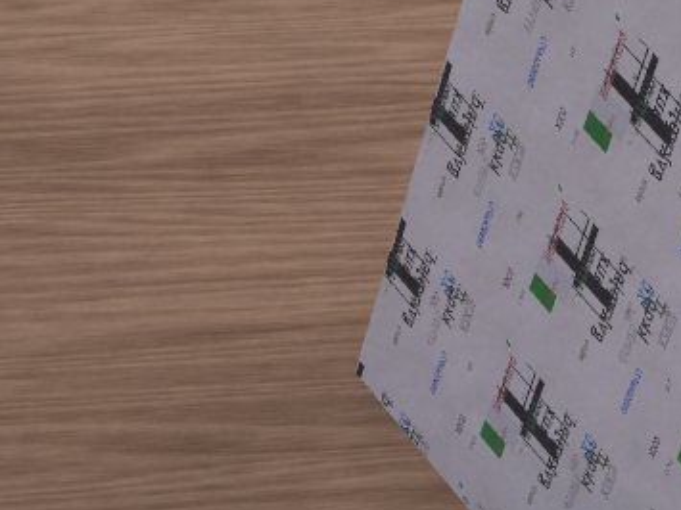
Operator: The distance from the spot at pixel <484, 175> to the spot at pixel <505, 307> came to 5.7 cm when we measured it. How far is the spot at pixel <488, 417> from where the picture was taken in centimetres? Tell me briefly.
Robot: Depth: 151 cm.
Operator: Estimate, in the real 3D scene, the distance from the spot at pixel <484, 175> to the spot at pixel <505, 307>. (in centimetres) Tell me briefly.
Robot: 5.7 cm
